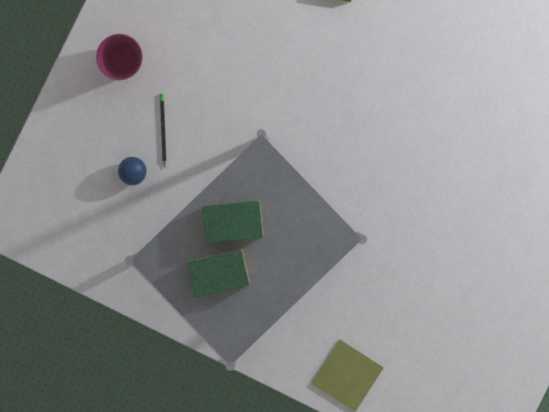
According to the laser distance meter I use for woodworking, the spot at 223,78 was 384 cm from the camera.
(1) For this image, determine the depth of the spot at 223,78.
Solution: 384 cm
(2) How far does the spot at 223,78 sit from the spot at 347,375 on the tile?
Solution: Approximately 64 cm
